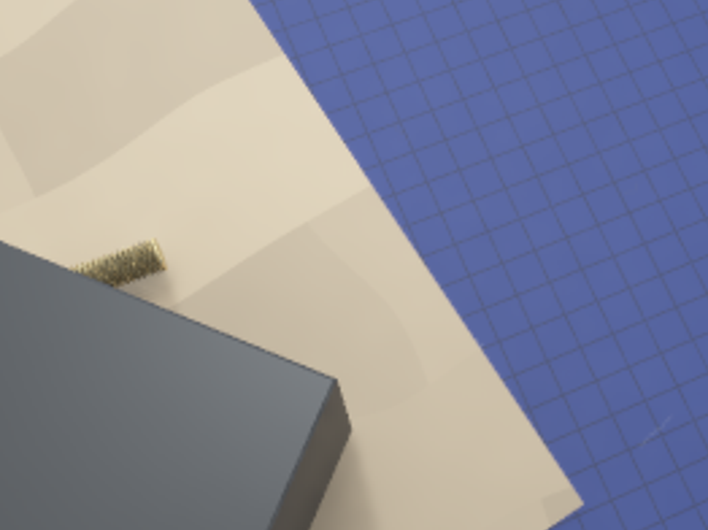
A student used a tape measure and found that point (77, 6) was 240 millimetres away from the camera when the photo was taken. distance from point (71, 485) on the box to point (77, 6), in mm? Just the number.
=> 149
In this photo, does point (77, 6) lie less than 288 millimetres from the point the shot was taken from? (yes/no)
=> Yes
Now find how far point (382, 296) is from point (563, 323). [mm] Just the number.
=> 45
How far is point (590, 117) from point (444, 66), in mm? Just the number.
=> 41
